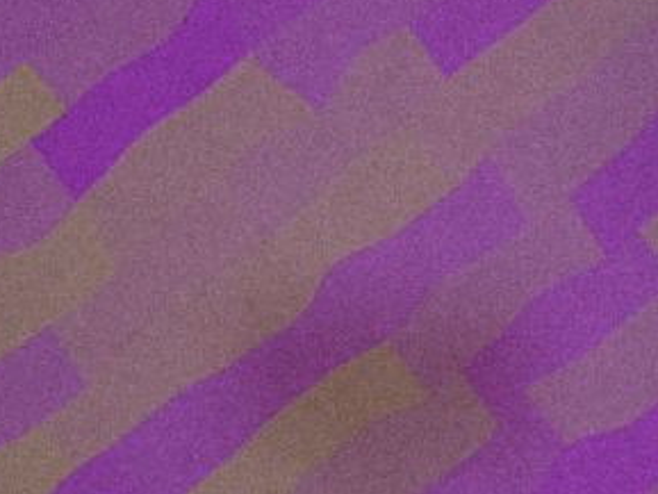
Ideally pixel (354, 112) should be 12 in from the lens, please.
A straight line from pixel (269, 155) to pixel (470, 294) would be 2.3 in long.
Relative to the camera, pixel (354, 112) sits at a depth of 9 in.
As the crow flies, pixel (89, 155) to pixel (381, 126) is 2.8 in.
